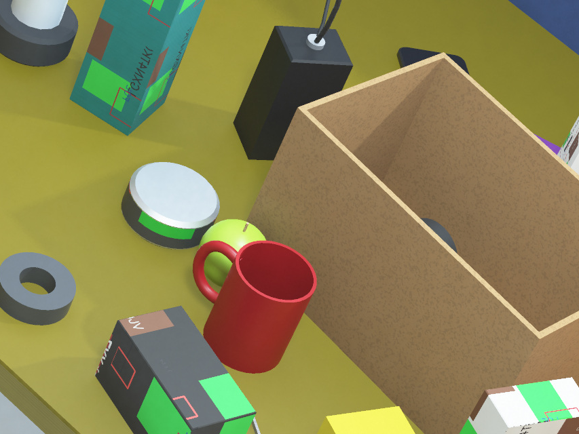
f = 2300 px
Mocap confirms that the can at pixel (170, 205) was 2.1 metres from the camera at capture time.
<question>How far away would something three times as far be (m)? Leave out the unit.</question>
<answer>6.3</answer>
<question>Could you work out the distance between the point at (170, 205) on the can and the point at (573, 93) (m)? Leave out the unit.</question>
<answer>0.6</answer>
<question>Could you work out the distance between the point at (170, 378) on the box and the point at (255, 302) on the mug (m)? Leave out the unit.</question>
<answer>0.12</answer>
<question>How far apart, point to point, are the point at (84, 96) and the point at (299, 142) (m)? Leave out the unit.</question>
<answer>0.26</answer>
